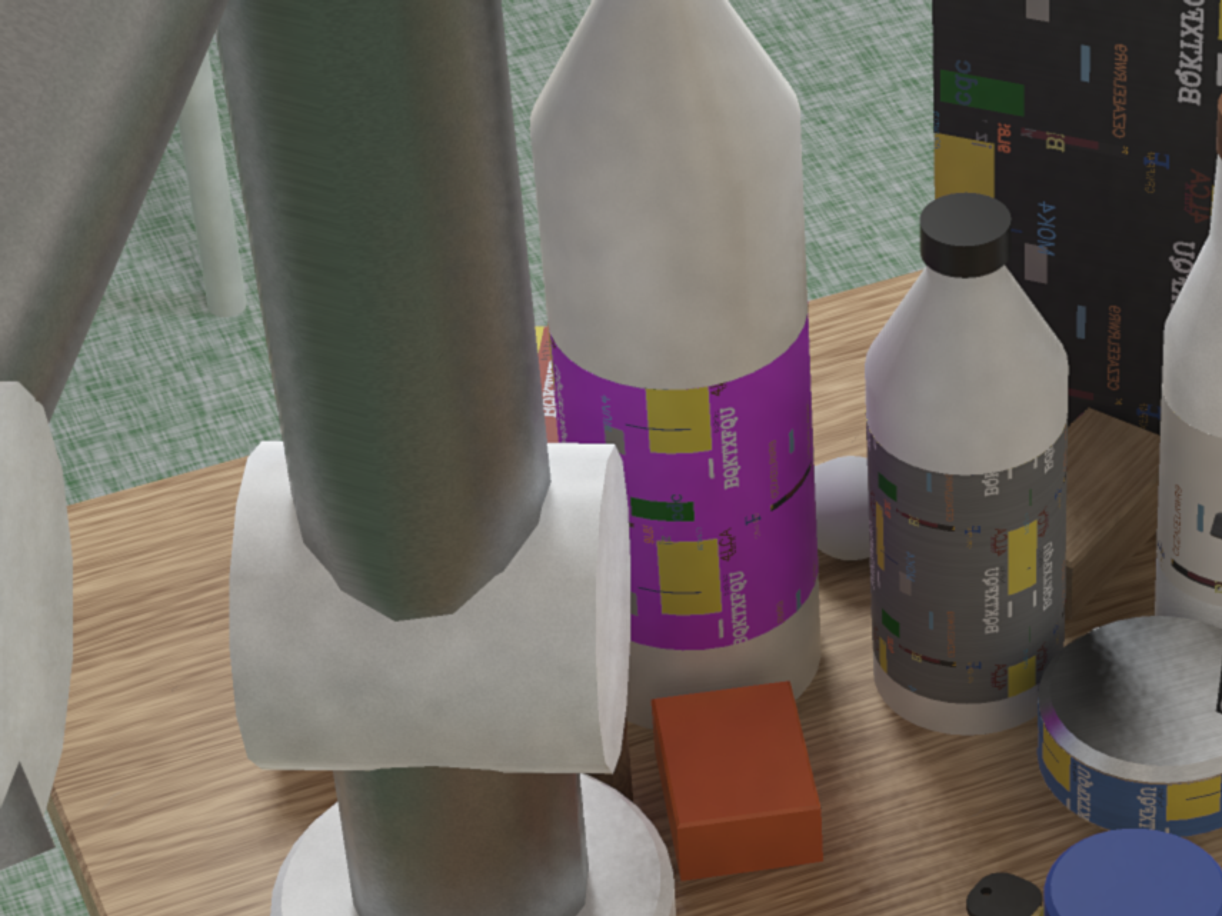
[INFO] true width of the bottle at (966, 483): 0.07m
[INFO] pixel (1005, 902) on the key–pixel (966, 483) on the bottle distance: 0.14m
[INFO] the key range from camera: 1.37m
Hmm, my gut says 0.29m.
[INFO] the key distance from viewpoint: 1.37m
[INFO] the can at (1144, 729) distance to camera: 1.39m
